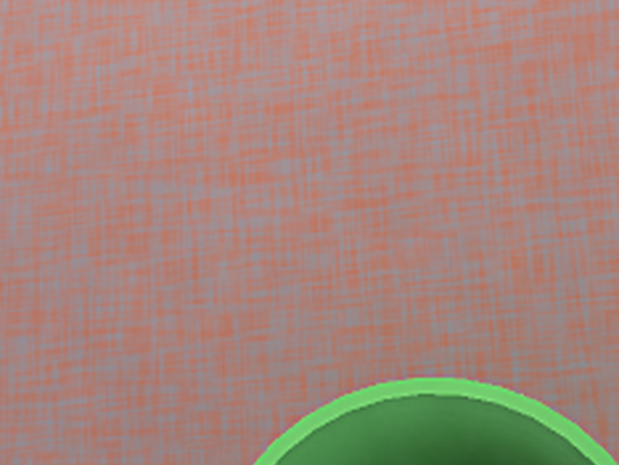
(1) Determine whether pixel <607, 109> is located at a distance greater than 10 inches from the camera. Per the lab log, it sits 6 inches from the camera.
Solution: no
